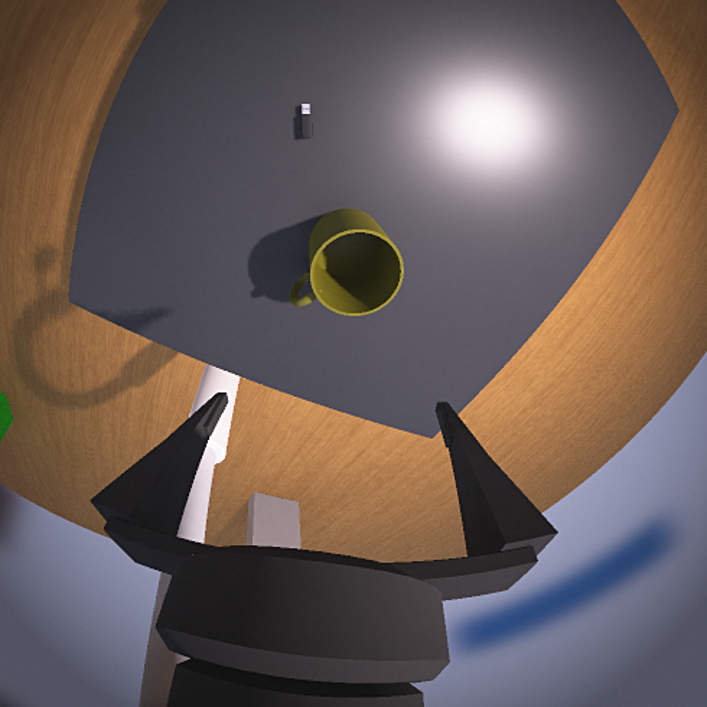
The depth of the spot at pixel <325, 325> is 43.8 centimeters.
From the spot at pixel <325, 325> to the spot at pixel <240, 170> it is 23.1 centimeters.
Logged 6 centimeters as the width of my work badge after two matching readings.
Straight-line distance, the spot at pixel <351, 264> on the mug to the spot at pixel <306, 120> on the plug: 18.2 centimeters.
